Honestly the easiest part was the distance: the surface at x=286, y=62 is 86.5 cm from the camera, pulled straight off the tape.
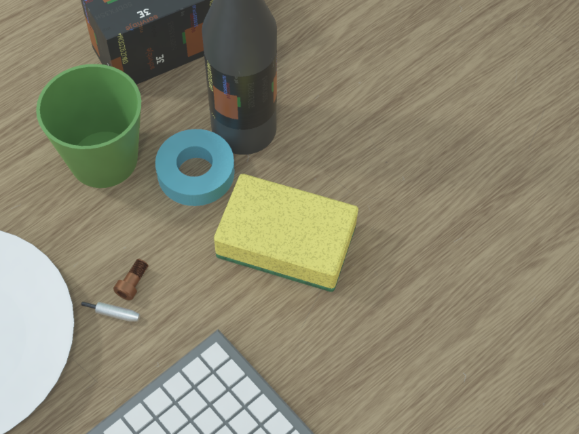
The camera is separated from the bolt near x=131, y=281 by 74.4 cm.
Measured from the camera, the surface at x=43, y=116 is 75.1 cm away.
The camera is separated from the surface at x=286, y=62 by 86.5 cm.
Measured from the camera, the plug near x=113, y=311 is 73.7 cm away.
